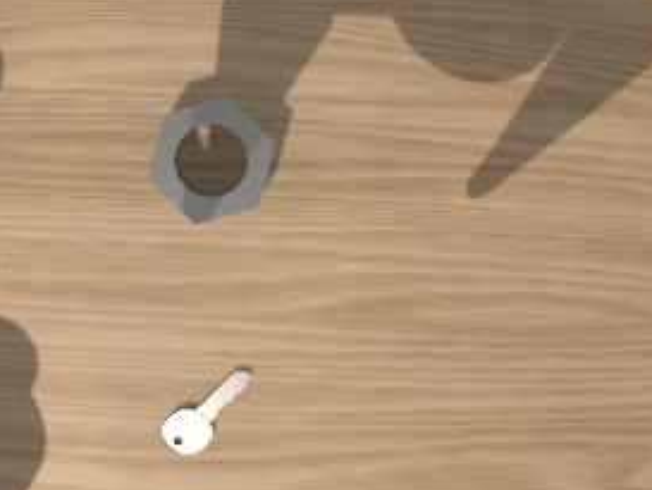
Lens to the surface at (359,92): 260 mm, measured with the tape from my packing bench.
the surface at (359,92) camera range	260 mm
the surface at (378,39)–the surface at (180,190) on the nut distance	89 mm
